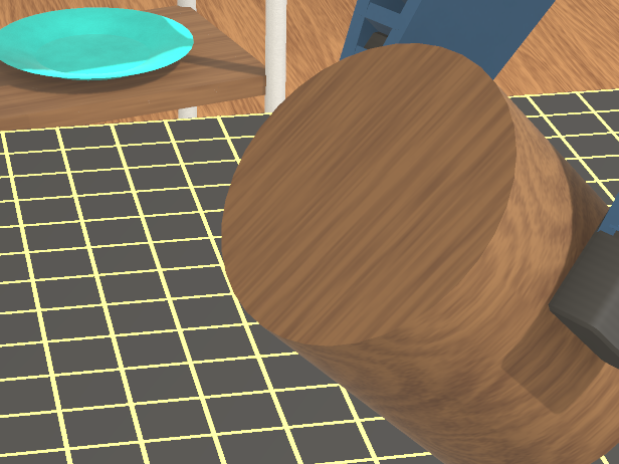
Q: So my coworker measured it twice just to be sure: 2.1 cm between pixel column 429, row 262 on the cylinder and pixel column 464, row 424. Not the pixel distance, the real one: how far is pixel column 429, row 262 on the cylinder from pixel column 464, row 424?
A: 2.1 cm
